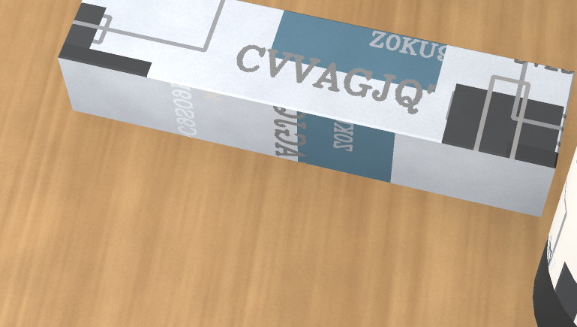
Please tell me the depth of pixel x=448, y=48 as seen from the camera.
approximately 0.56 meters
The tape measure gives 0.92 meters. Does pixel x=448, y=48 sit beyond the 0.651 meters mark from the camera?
yes
